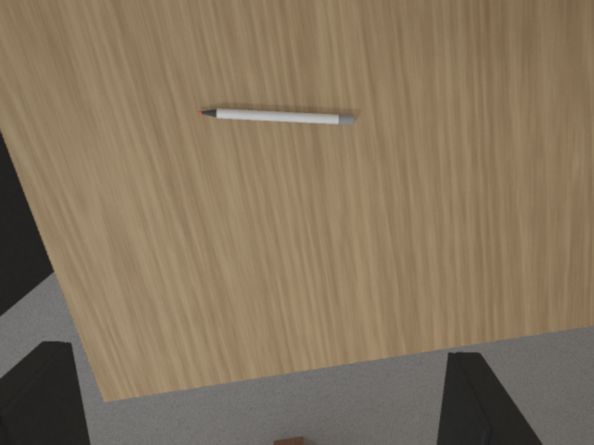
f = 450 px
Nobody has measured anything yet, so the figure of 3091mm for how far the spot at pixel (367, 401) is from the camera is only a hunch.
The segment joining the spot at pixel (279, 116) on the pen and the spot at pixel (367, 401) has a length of 1293mm.
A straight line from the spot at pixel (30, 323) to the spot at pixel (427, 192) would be 1353mm long.
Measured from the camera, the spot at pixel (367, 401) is 1436mm away.
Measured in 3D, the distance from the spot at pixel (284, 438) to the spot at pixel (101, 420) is 597mm.
